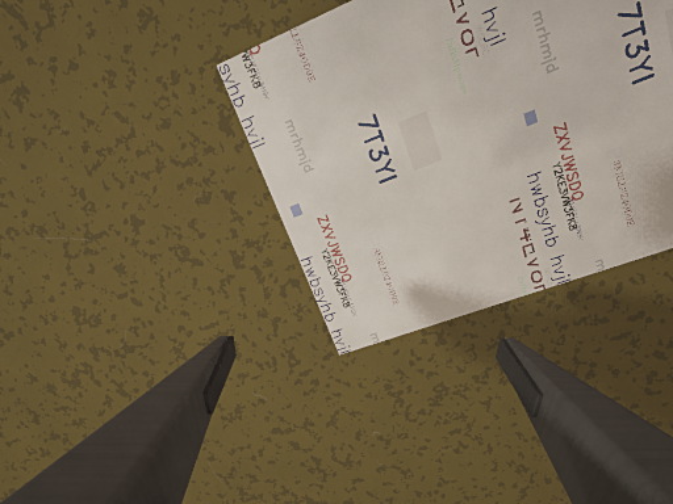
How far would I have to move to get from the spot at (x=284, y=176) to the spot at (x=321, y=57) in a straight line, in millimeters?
Roughly 75 millimeters
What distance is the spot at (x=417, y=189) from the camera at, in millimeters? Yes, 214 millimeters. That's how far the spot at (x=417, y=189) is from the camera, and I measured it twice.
214 millimeters
